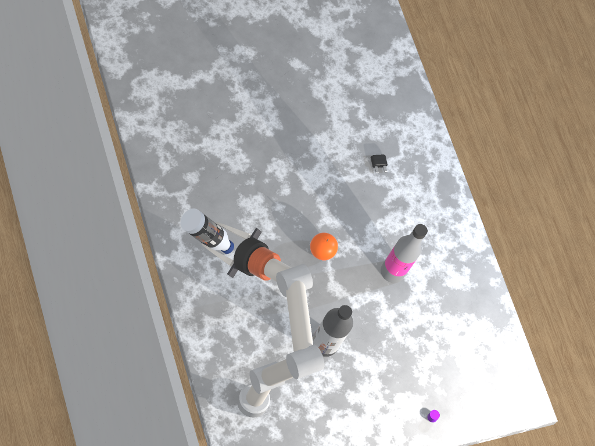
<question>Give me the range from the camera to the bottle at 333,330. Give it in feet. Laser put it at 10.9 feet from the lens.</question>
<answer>10.9 feet</answer>
